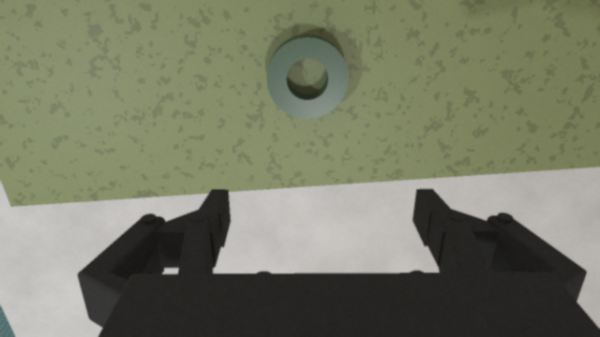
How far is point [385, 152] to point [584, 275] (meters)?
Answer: 0.265
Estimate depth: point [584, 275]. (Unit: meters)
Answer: 0.113
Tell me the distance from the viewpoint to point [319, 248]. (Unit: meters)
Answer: 0.417
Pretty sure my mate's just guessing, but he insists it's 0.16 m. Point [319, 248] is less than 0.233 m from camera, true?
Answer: no
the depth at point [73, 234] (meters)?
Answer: 0.407
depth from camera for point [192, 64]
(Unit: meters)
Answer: 0.342
